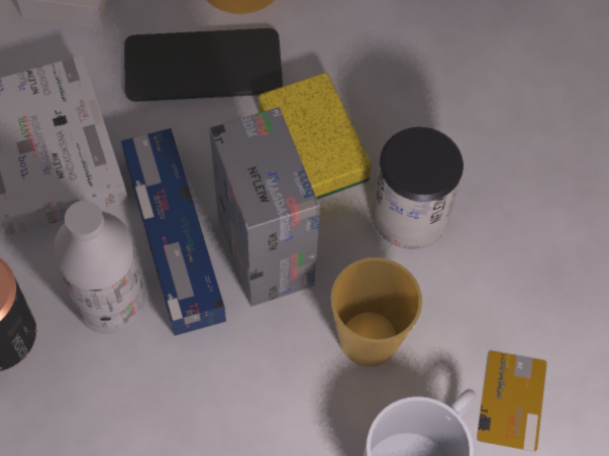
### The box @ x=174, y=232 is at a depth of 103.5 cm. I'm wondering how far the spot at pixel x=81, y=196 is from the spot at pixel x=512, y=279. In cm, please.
36.1

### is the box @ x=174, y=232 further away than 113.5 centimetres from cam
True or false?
False

